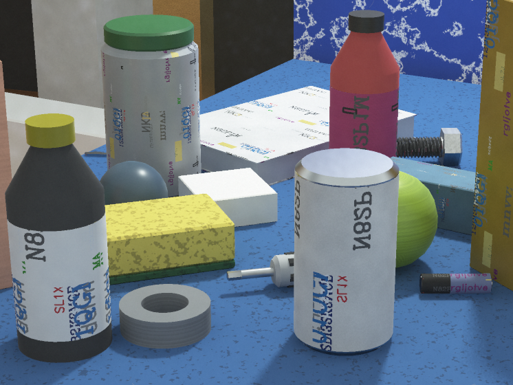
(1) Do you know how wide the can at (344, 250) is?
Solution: 64 millimeters
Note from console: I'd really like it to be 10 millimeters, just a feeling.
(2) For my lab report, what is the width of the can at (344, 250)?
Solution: 64 millimeters
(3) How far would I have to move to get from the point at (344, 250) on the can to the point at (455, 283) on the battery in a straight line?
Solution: 144 millimeters
